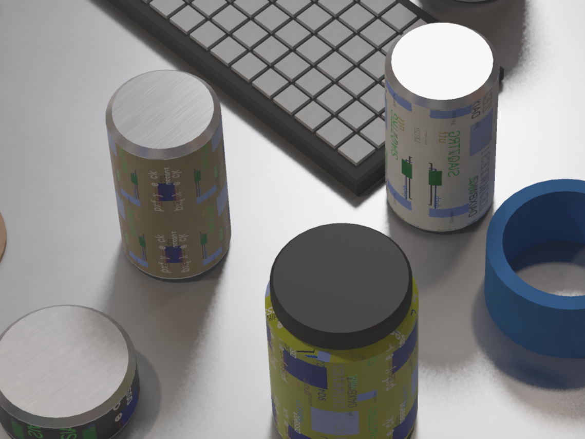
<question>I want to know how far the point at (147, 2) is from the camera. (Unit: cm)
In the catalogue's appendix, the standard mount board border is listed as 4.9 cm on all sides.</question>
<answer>174</answer>
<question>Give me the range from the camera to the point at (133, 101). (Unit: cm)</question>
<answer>155</answer>
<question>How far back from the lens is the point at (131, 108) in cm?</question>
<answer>154</answer>
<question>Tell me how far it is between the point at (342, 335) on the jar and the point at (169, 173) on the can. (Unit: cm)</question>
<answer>16</answer>
